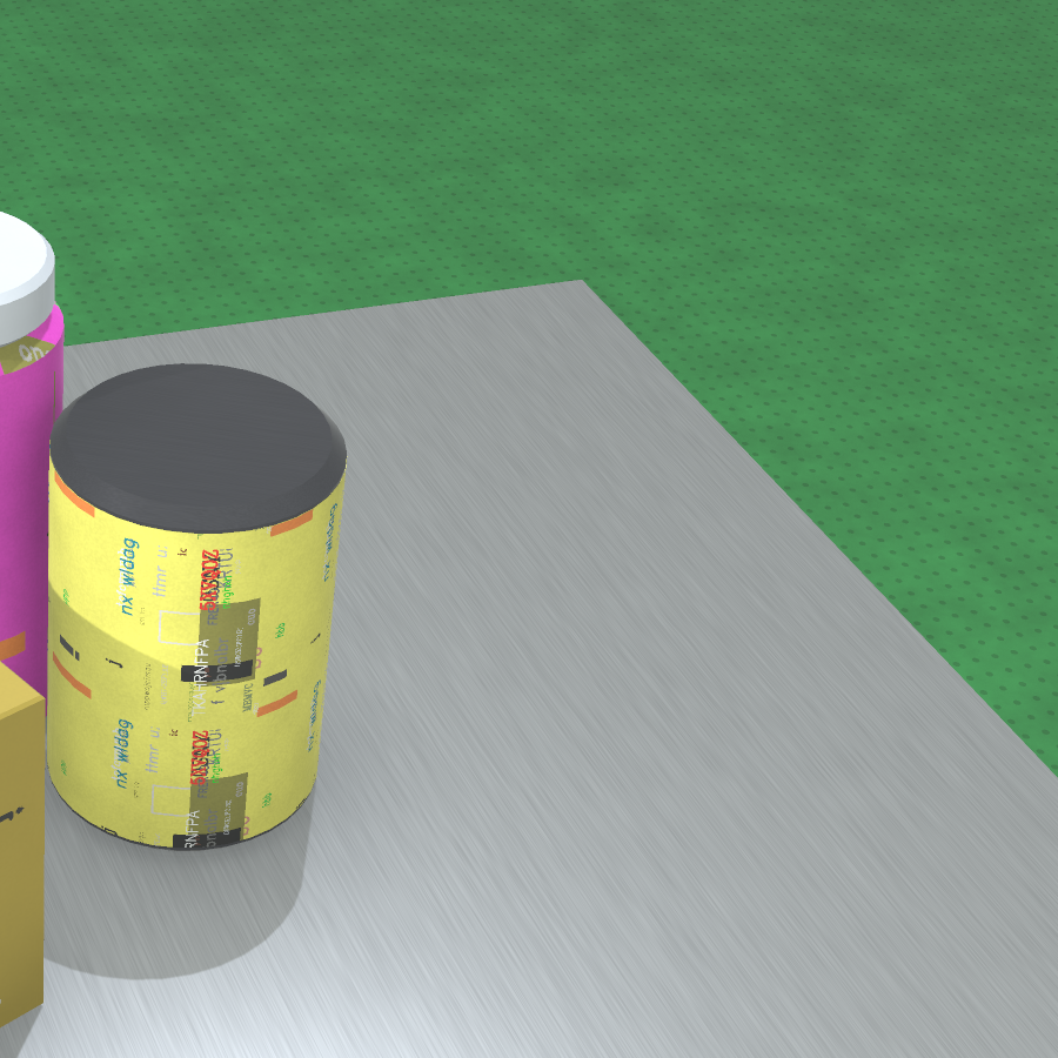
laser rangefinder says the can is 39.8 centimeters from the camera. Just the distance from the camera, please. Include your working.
Depth ≈ 39.8 cm (as stated)
Answer: 39.8 cm
